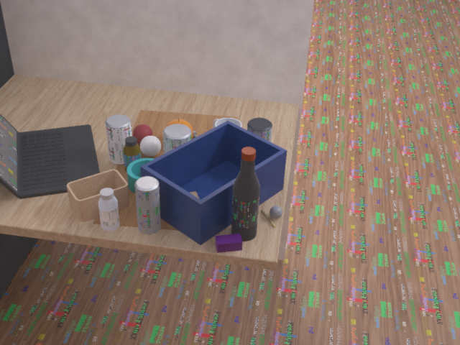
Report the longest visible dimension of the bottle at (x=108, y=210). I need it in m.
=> 0.1 m
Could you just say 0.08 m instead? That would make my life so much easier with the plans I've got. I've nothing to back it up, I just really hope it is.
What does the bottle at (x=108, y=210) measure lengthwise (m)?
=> 0.1 m
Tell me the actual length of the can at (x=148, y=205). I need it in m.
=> 0.14 m
